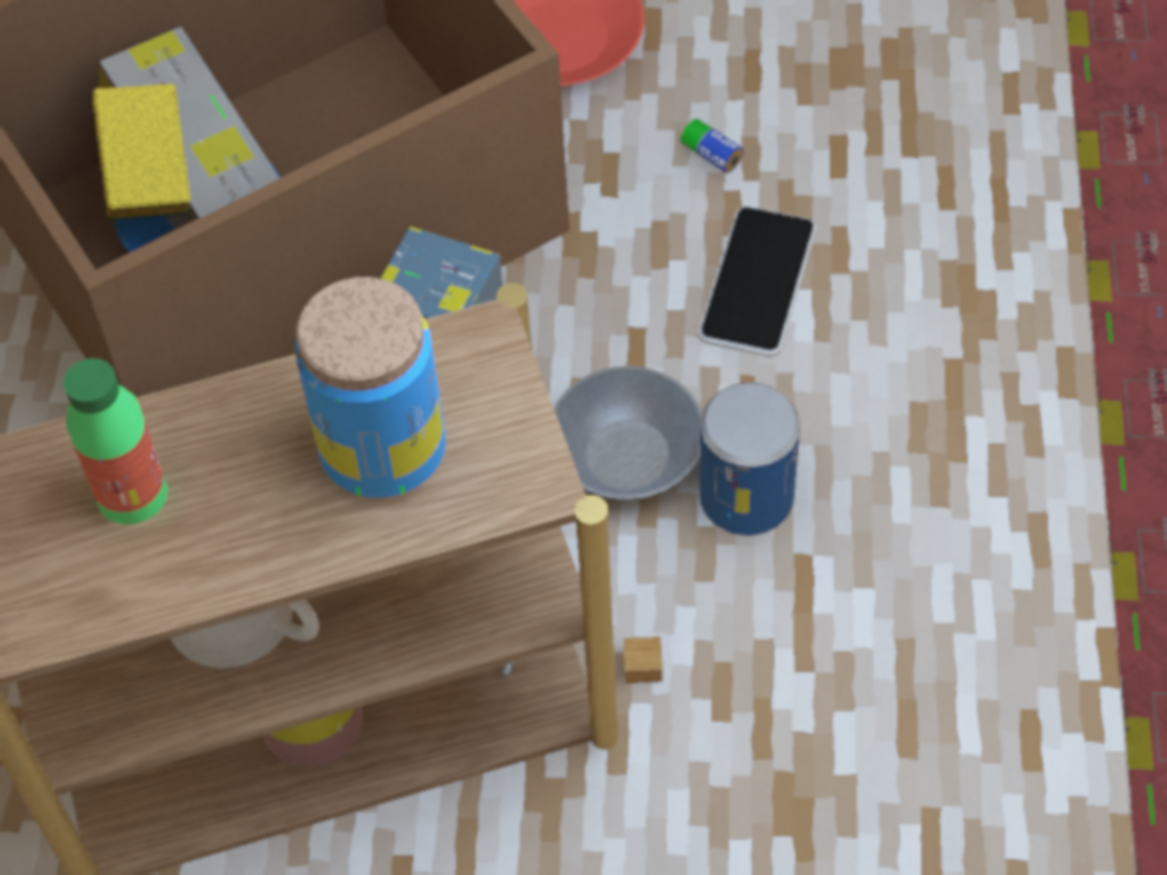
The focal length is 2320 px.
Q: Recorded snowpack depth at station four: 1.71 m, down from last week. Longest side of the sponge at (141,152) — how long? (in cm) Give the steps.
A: Distance from the camera ~ 181.5 cm
Opposite edges: (133, 86), (149, 216)
Span in pixels = sqrt((149 - 133)**2 + (216 - 86)**2) = 131 px
Actual span = distance from the camera * span in pixels / focal length = 181.5 * 131 / 2320 = 10.2 cm
